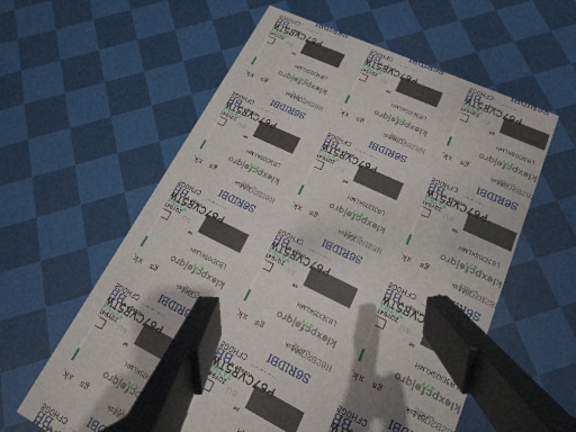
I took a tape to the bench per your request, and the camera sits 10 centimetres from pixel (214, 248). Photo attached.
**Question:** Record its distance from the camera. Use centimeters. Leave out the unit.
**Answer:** 10

